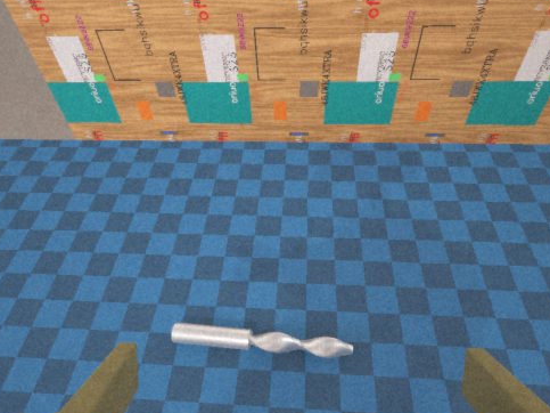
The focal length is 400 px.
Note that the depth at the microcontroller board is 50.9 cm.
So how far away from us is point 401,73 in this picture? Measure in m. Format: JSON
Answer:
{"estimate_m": 0.649}
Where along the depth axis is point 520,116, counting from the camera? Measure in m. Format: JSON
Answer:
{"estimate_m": 0.695}
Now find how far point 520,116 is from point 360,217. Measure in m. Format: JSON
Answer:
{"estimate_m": 0.567}
